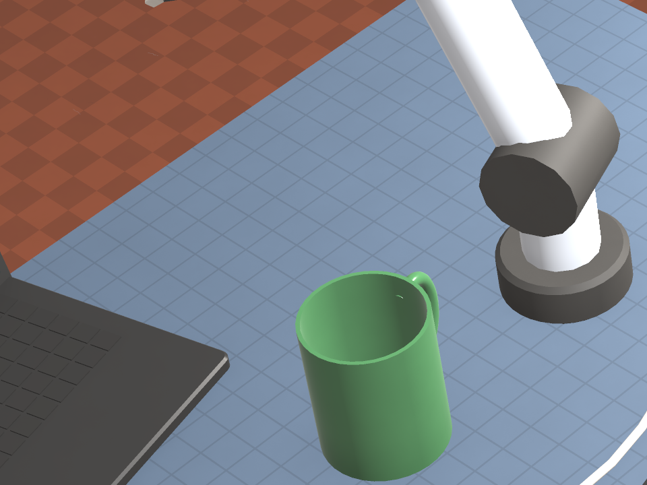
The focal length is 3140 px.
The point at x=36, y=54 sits 387 cm from the camera.
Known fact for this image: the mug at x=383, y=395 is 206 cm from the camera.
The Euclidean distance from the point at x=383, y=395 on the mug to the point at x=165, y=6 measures 191 cm.
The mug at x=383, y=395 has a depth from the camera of 206 cm.
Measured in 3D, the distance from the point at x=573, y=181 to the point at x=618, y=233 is 11 cm.
